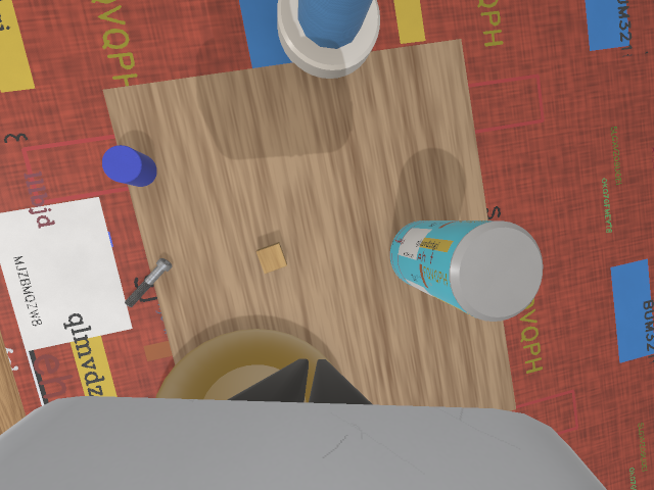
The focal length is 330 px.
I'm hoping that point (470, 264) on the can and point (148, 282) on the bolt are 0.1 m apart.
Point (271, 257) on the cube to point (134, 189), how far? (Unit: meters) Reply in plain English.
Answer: From point (271, 257) on the cube to point (134, 189) it is 0.134 m.
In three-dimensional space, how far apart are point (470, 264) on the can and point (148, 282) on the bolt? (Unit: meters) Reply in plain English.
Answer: Going straight from point (470, 264) on the can to point (148, 282) on the bolt covers 0.258 m.
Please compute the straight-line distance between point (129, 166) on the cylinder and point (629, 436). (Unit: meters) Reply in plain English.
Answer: The segment joining point (129, 166) on the cylinder and point (629, 436) has a length of 0.6 m.
